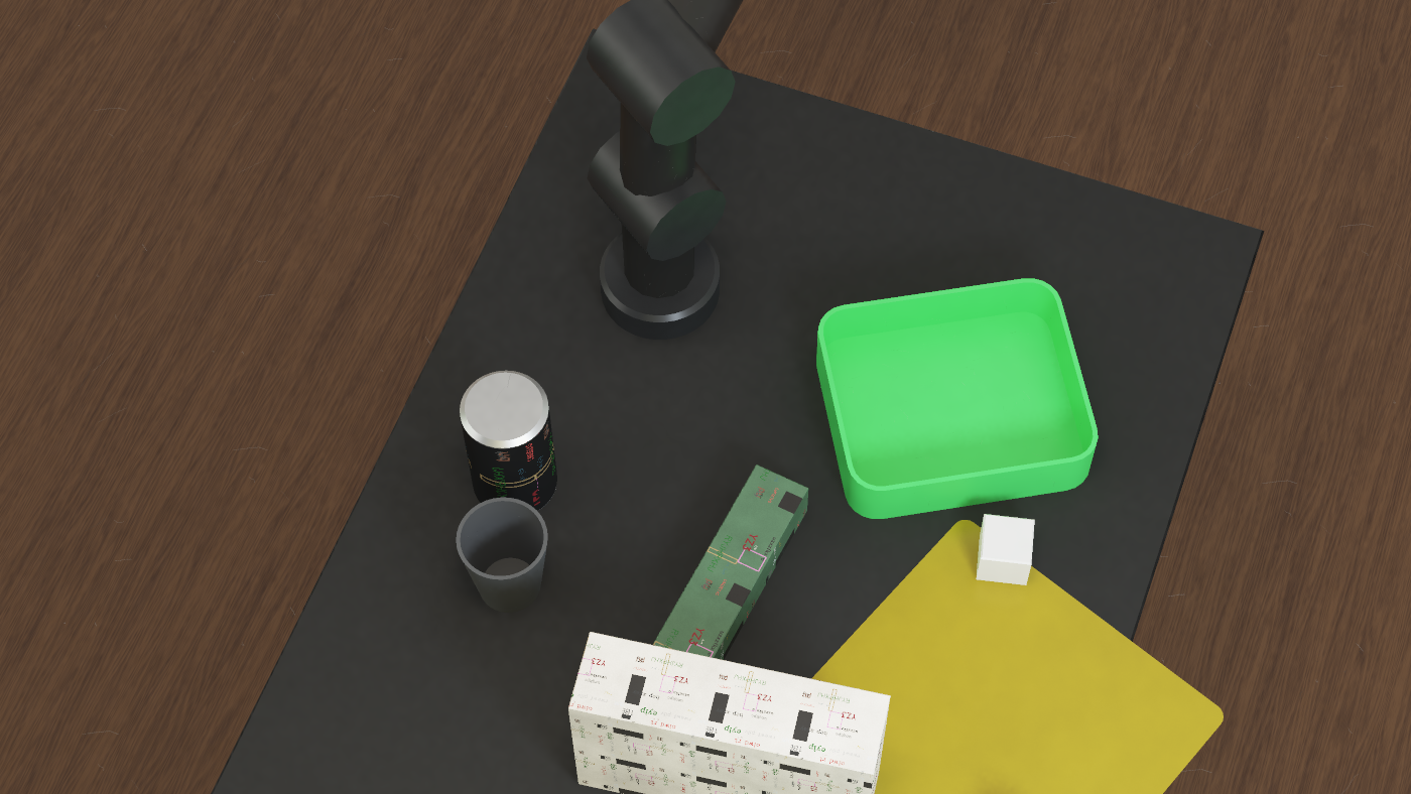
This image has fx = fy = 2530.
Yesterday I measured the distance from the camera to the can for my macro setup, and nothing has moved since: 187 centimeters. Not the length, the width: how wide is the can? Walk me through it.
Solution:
Distance from the camera ~ 187.0 cm (as stated)
Edges: (465, 447), (551, 436)
Size in pixels = sqrt((551 - 465)**2 + (447 - 436)**2) = 87 px
Real size = distance from the camera * size in pixels / focal length = 187.0 * 87 / 2530 = 6.4 cm
